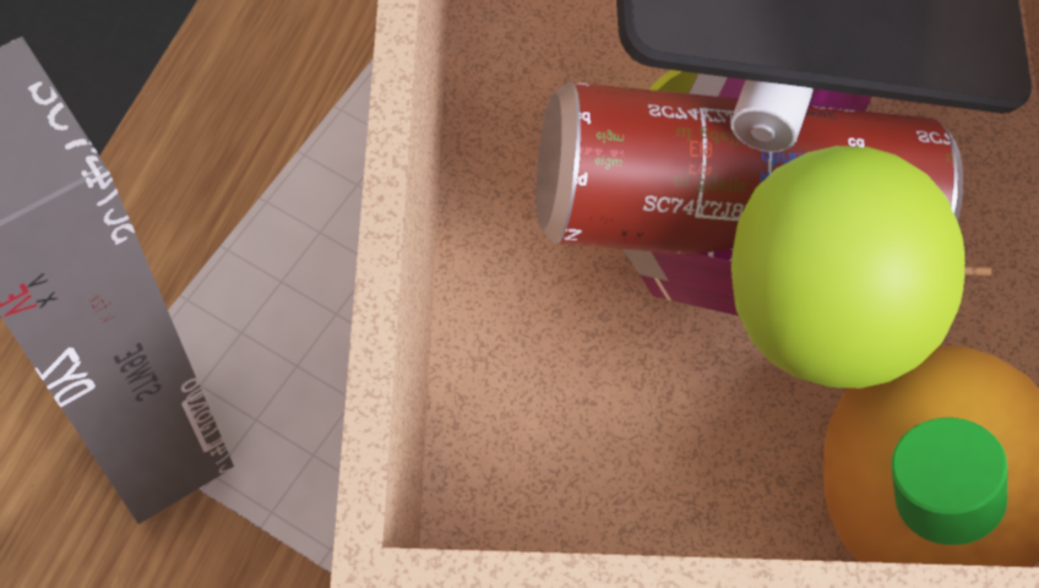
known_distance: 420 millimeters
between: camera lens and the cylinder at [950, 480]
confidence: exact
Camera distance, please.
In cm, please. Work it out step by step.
Depth = 42.0 cm (from the question)
Answer: 42.0 cm
